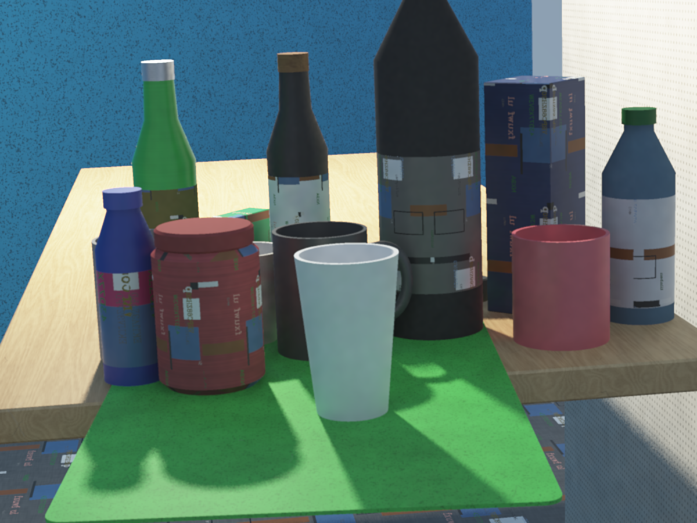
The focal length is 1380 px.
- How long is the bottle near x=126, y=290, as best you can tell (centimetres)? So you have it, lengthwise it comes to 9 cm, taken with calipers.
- 9cm.
